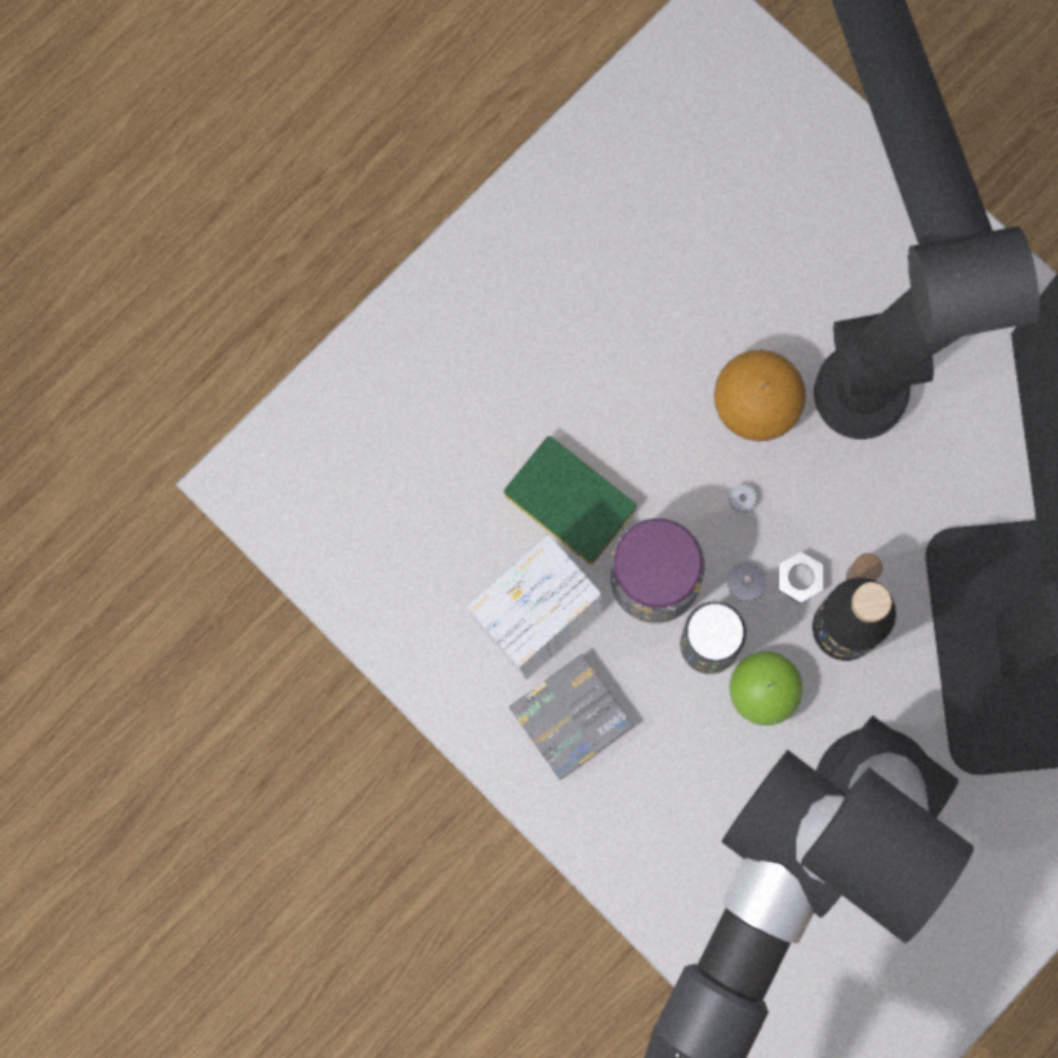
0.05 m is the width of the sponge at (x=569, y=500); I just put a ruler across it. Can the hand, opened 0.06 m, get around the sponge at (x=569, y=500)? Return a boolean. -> true
